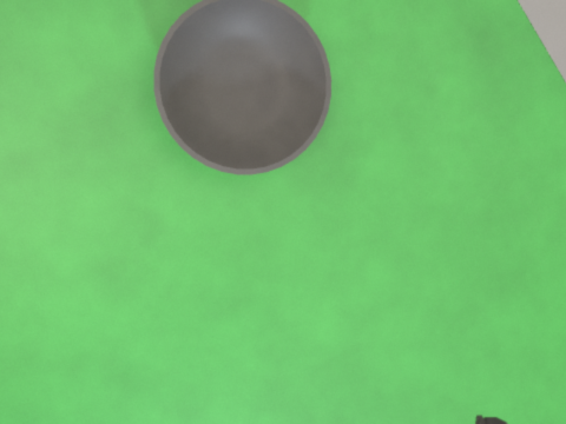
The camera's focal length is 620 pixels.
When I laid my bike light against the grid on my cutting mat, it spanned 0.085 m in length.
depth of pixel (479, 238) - 0.395 m.
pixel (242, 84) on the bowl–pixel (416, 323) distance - 0.181 m.
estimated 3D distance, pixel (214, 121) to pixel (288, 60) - 0.054 m.
